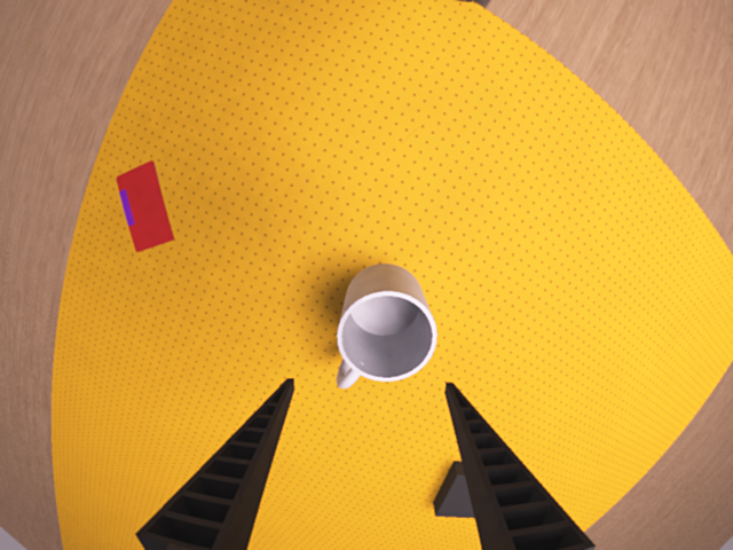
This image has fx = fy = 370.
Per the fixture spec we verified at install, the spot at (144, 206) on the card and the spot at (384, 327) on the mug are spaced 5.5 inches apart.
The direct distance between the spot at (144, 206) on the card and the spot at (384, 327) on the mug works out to 5.5 inches.
